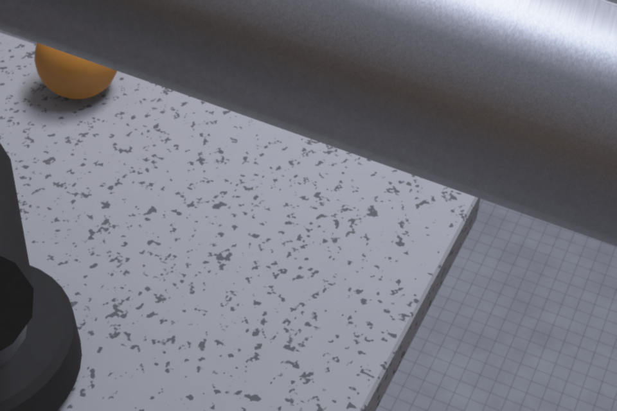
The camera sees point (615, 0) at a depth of 2088mm.
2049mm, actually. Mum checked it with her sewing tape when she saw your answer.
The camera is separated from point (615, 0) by 2049mm.
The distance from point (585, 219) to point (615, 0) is 1930mm.
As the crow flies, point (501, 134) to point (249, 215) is 370mm.
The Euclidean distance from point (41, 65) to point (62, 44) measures 395mm.
